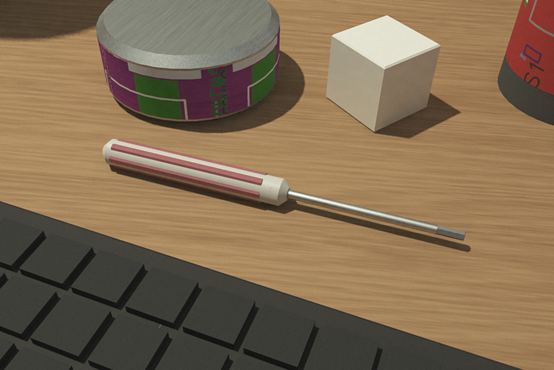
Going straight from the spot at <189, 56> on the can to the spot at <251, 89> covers 3 cm.
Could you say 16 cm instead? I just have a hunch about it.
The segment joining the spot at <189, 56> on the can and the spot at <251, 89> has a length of 3 cm.
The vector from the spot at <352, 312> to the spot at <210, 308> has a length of 5 cm.
